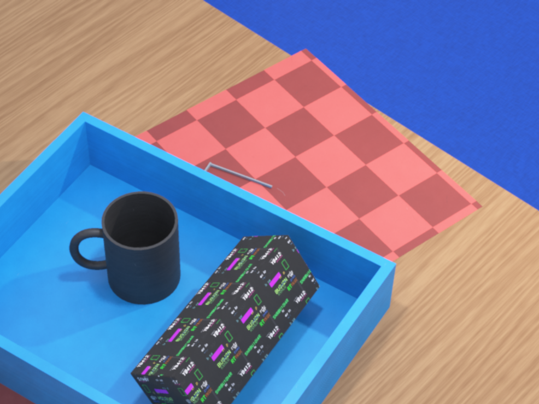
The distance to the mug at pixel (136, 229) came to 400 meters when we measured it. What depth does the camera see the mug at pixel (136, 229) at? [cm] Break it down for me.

400 meters can't be right, so I'll go by the picture.
Physical size ≈ 11.4 cm
Edge pixels: (103, 212), (176, 286)
Size in pixels = √((176 - 103)² + (286 - 212)²) = 104 px
Focal length ≈ 1350 px
Depth = focal length × physical size / size in pixels = 1350 × 11.4 / 104 = 148.0 cm
